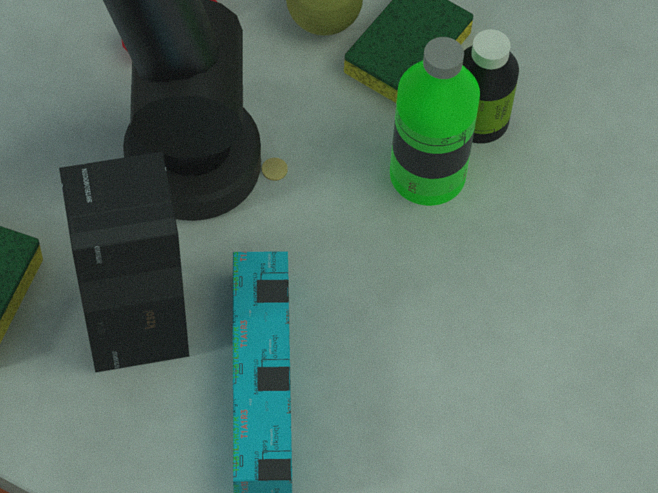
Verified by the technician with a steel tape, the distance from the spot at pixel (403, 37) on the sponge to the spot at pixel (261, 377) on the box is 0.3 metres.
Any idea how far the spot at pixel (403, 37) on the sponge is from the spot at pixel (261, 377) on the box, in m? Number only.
0.3
